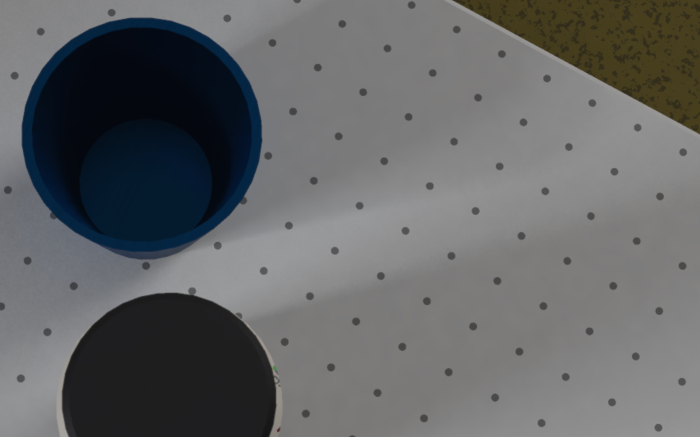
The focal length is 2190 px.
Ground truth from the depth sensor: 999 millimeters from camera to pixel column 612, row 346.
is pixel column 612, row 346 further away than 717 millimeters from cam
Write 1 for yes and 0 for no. 1
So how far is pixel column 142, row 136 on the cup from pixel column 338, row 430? 160 millimeters
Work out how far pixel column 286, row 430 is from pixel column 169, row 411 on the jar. 200 millimeters
